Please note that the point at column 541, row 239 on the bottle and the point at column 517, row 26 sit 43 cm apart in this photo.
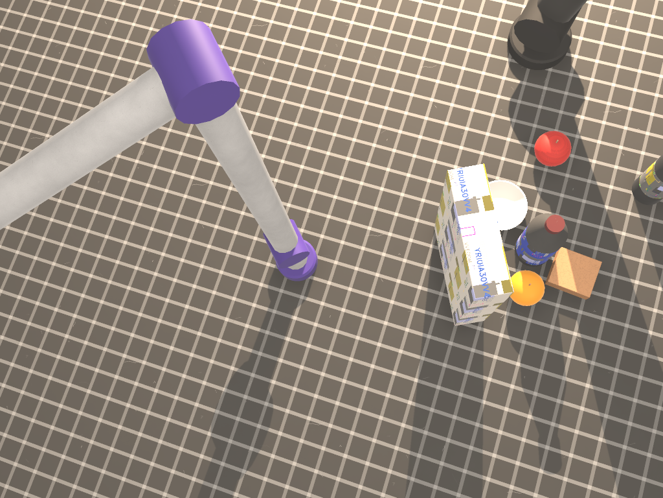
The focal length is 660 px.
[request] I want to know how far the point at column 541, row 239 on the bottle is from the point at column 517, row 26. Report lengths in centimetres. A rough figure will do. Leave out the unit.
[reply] 43
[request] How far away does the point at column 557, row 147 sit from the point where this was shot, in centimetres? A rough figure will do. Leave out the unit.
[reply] 124
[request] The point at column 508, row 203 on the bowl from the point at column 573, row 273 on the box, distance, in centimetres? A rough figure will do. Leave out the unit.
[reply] 18
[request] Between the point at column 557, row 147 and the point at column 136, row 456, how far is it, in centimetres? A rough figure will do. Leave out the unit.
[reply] 98
